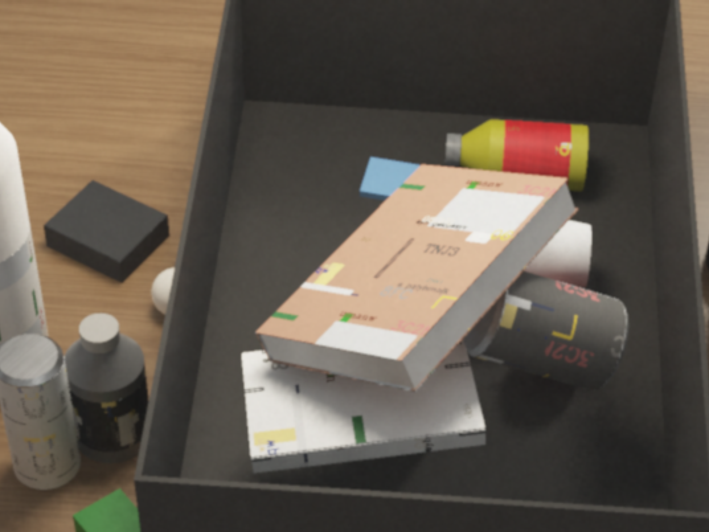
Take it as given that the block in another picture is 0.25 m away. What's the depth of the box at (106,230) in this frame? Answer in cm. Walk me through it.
Actual size: about 9.1 cm
Edges: (61, 208), (151, 252)
Apparent size = sqrt((151 - 61)^2 + (252 - 208)^2) = 100 px
Focal length: about 1790 px
Distance from the camera = focal length * actual size / apparent size = 1790 * 9.1 / 100 = 162.9 cm
